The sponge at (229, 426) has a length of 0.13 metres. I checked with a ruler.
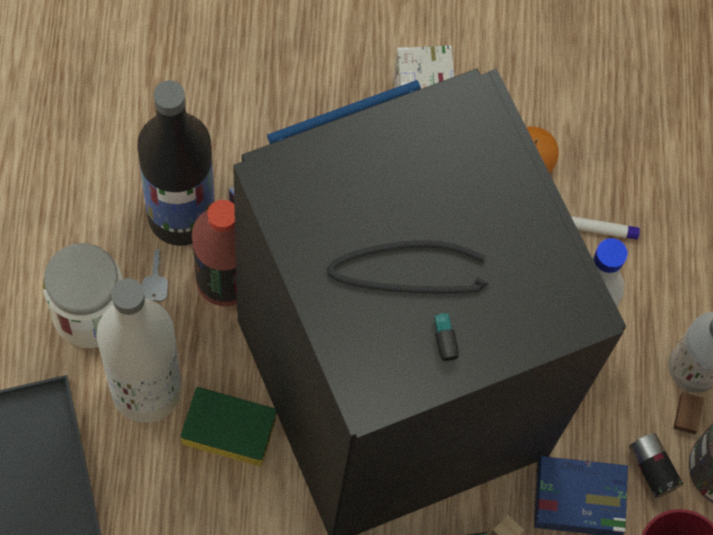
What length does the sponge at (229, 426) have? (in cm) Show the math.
Physical size = 13.0 cm (from the question)
Answer: 13.0 cm
